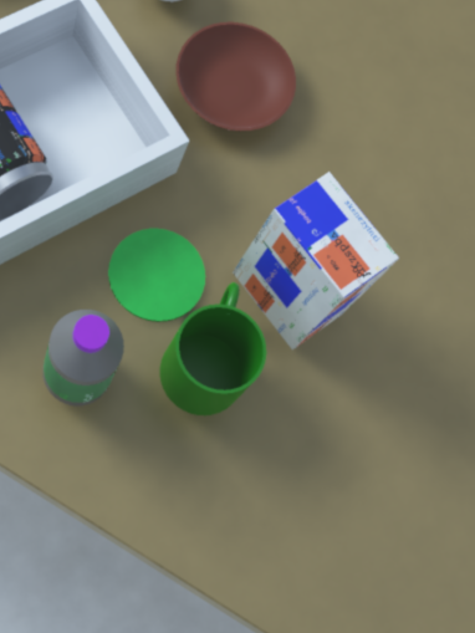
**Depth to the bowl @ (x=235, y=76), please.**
120.9 centimeters.

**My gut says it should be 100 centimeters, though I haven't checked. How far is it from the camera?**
120.9 centimeters.

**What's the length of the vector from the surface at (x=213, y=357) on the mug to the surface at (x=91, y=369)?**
17 centimeters.

